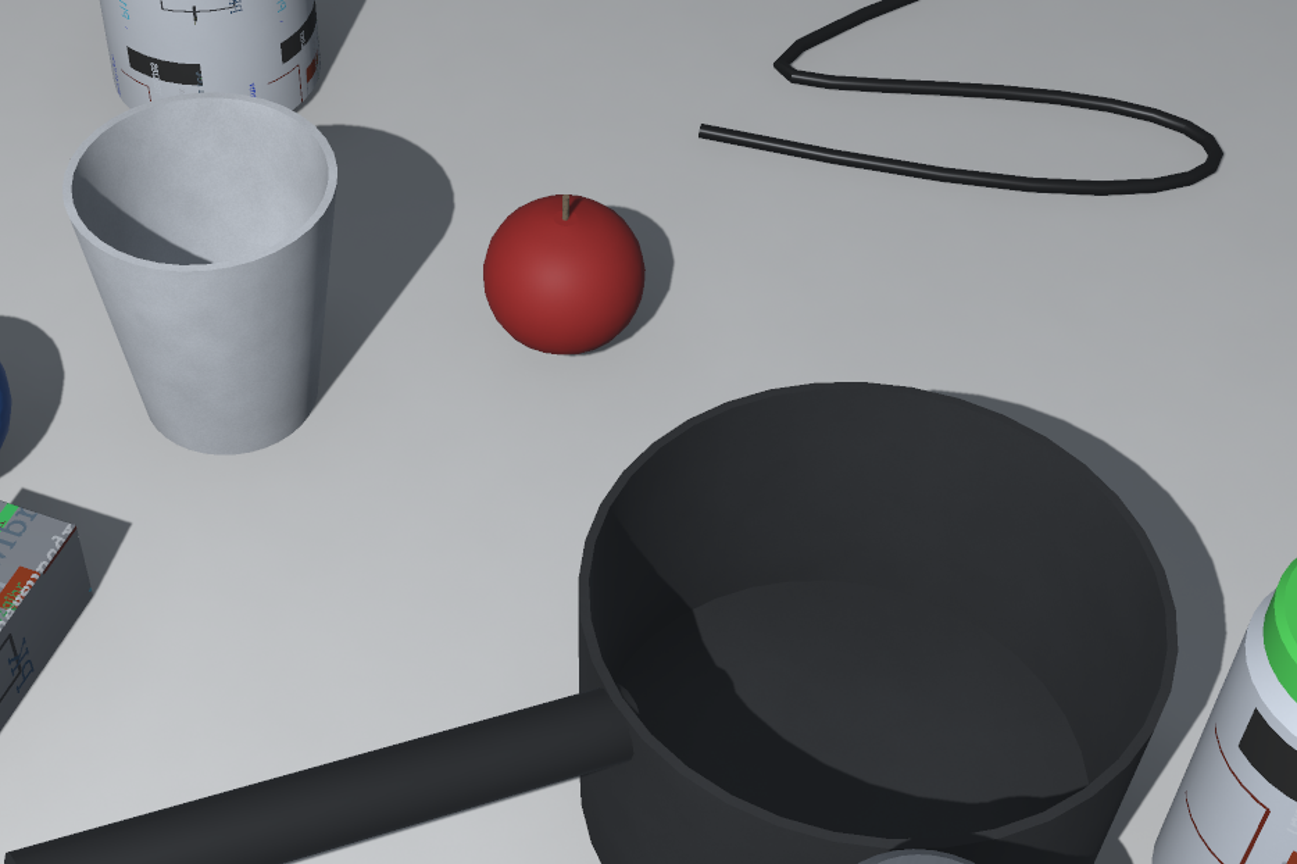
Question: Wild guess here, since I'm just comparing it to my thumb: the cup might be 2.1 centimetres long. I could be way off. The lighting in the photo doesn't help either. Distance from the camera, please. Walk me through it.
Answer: Real size ≈ 12.4 cm
Edges: (166, 97), (298, 427)
Size in pixels = √((298 − 166)² + (427 − 97)²) = 355 px
Focal length ≈ 2130 px
Depth = focal length × real size ÷ size in pixels = 2130 × 12.4 ÷ 355 = 74.4 cm
